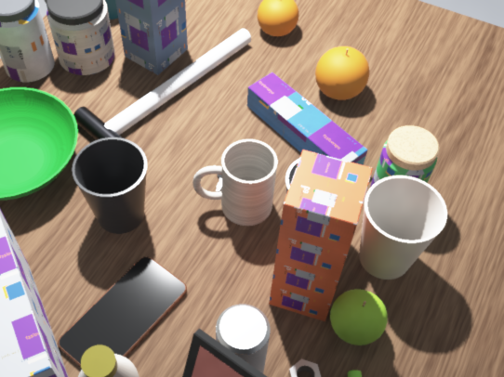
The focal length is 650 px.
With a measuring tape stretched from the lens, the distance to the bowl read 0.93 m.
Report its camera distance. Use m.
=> 0.93 m
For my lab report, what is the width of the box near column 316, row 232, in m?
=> 0.07 m
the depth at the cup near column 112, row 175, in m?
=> 0.849 m
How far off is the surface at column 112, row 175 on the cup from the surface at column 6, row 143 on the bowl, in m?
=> 0.191 m
